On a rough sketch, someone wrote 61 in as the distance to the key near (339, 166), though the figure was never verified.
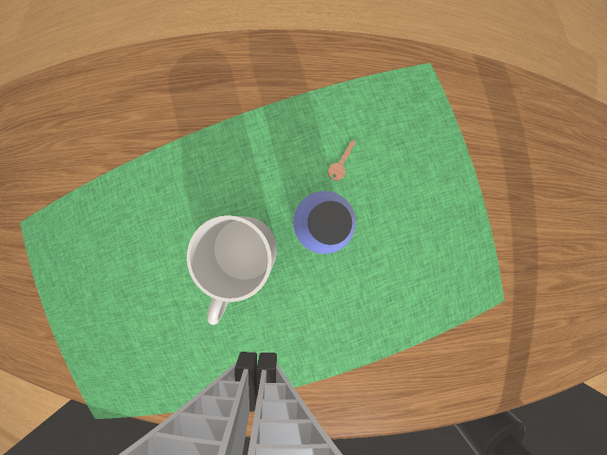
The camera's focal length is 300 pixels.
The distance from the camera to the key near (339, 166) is 13 in.
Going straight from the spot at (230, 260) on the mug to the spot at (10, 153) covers 16 in.
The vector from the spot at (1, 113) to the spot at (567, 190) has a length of 36 in.
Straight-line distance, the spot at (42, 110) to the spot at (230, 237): 14 in.
